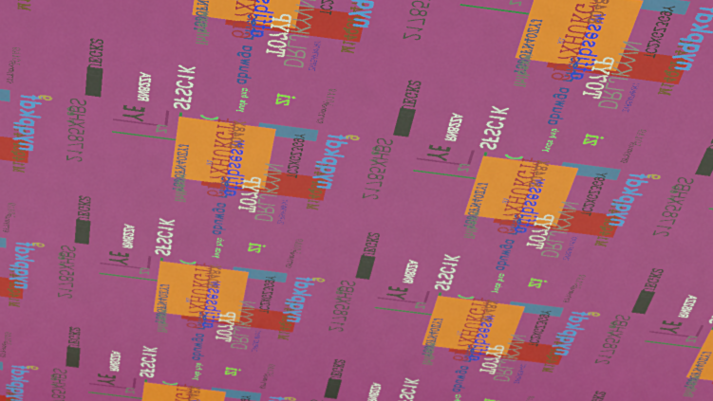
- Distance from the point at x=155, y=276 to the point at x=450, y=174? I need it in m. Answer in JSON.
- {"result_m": 0.094}
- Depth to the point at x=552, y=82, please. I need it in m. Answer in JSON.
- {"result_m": 0.597}
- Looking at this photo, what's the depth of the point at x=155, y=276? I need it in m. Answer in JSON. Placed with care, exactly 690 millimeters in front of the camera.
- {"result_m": 0.69}
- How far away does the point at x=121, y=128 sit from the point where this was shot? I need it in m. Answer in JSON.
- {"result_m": 0.629}
